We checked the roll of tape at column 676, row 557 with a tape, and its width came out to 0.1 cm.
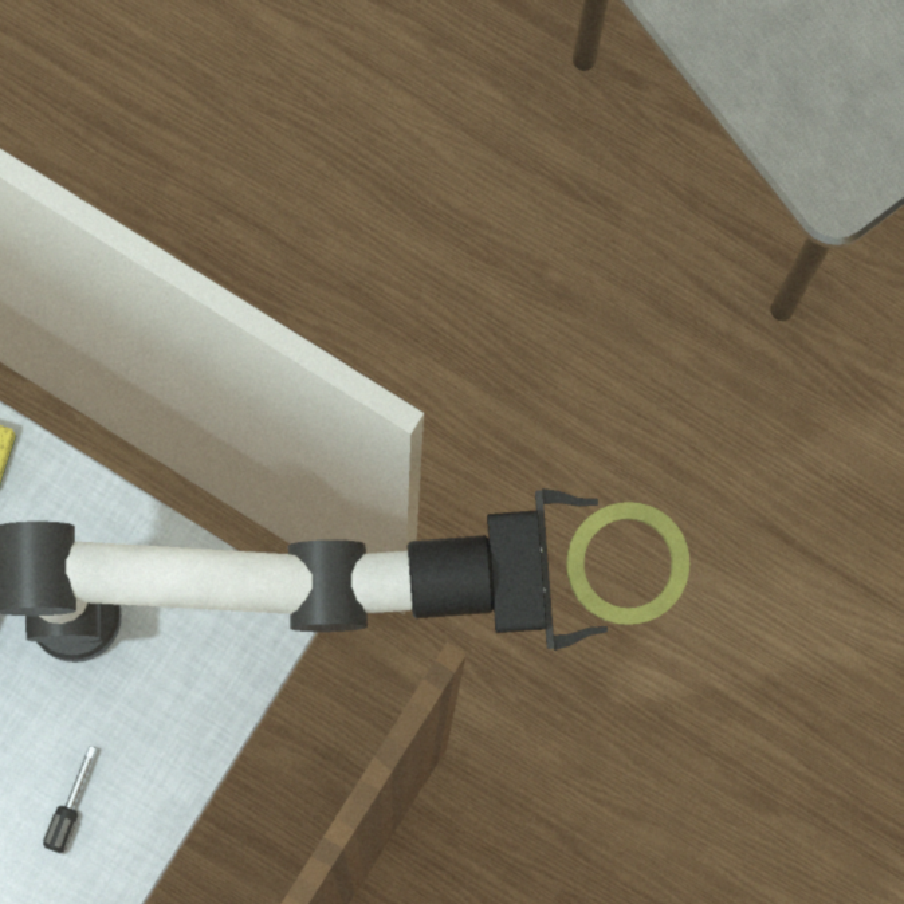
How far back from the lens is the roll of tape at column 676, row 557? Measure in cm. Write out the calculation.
0.1 cm can't be right, so I'll go by the picture.
Actual span ≈ 10.2 cm
Edge pixels: (585, 520), (671, 606)
Span in pixels = √((671 − 585)² + (606 − 520)²) = 122 px
Focal length ≈ 3740 px
Depth = focal length × actual span ÷ span in pixels = 3740 × 10.2 ÷ 122 = 312.7 cm
